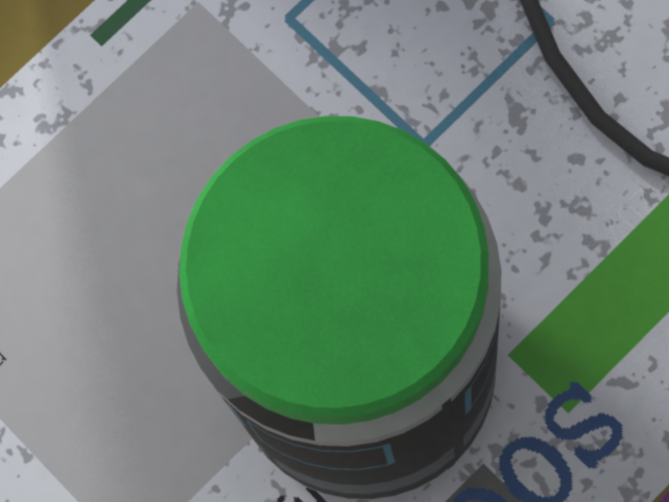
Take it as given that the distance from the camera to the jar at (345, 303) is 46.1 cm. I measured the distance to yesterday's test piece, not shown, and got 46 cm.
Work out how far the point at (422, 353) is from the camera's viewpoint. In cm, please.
45.7 cm
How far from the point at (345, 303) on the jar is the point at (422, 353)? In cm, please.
2.3 cm
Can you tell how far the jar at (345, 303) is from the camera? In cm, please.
46.1 cm
